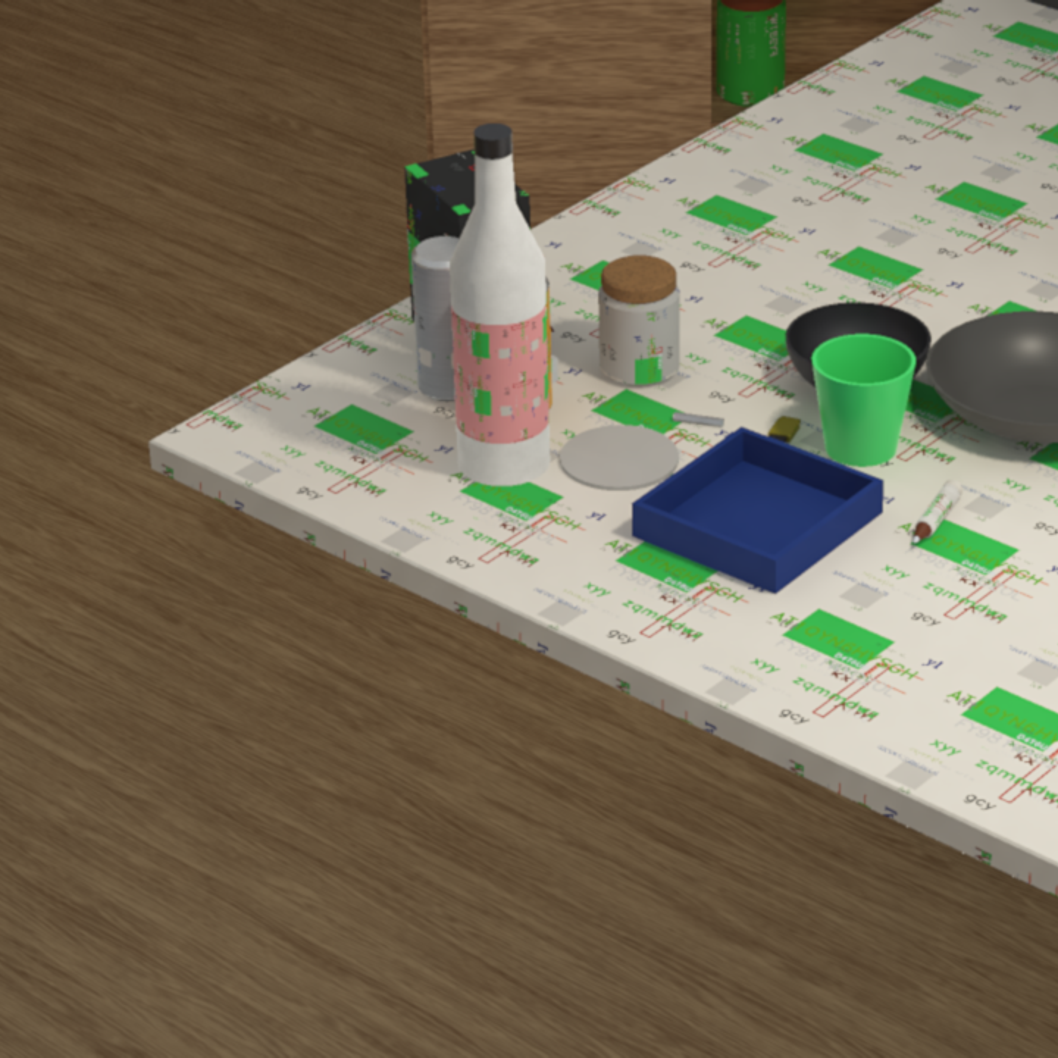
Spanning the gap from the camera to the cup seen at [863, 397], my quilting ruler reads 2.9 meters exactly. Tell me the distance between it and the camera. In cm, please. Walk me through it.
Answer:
Depth = 290.0 cm (your figure)
No estimate is needed, so the answer is 290.0 cm.
